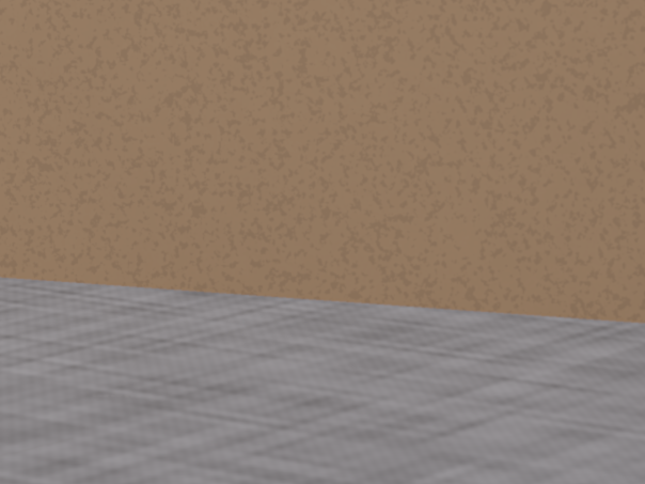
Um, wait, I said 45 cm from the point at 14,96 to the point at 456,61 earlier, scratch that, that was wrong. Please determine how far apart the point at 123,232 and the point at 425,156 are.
6.1 cm
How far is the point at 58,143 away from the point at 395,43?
6.9 cm
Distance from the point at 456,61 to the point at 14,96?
8.7 cm
